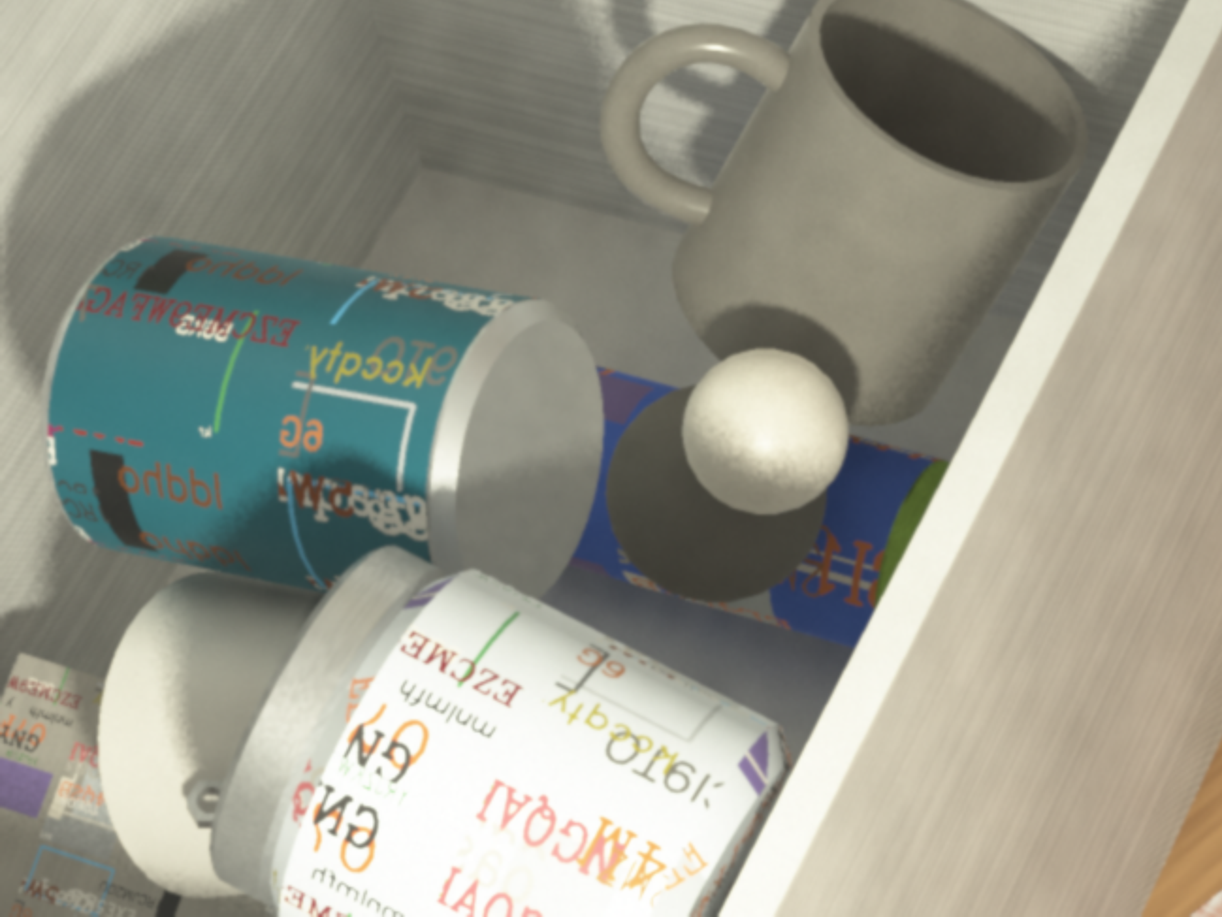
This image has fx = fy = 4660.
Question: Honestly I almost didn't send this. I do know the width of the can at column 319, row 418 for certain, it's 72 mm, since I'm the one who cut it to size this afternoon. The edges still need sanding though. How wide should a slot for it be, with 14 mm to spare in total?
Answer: 86 mm.

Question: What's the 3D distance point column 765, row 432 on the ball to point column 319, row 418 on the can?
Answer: 127 mm.

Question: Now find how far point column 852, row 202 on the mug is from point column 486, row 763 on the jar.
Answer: 240 mm.

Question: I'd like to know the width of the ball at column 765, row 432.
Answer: 39 mm.

